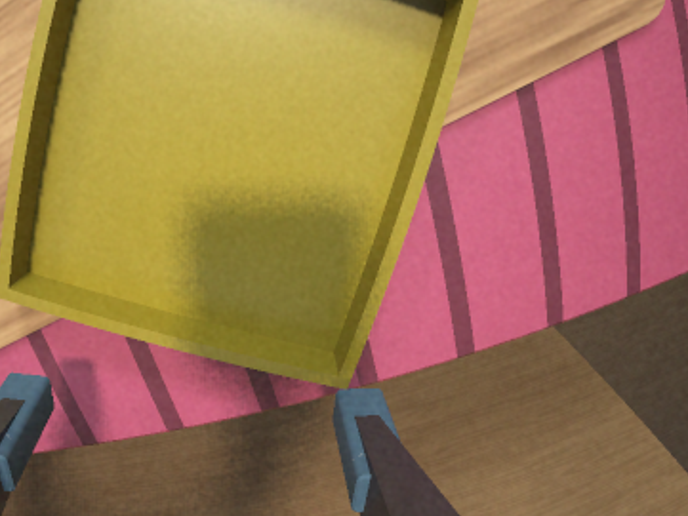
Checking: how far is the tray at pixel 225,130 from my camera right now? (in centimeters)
Around 11.4 cm.
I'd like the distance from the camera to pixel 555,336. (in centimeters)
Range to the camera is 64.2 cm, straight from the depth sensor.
64.2 cm.
